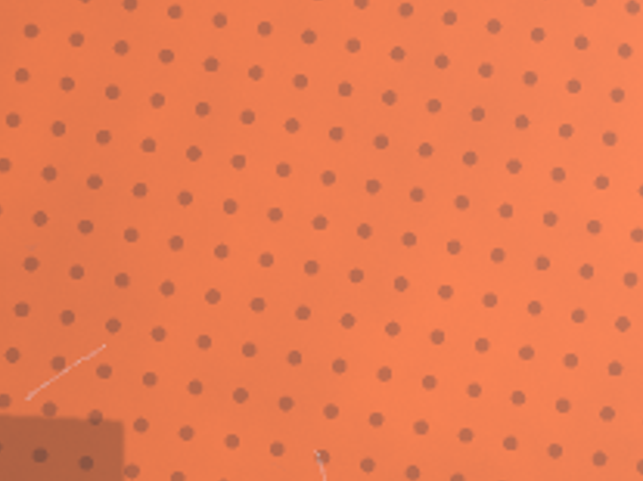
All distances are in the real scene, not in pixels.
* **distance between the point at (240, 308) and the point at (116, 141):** 5.1cm.
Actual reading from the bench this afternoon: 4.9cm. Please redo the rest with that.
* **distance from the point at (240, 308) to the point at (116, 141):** 4.9cm.
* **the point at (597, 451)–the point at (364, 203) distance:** 8cm.
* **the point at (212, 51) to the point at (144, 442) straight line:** 9.3cm.
